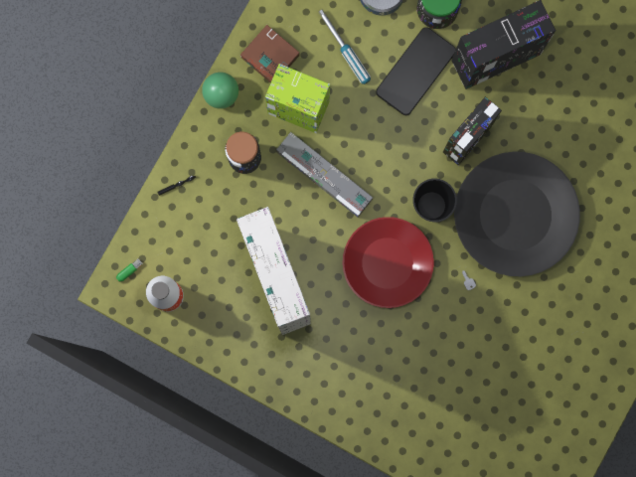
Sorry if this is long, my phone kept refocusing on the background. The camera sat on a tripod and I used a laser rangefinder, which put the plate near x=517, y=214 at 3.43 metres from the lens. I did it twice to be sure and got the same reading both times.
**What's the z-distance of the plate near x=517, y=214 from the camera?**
3.43 metres

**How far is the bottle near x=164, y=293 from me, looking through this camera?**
3.25 metres

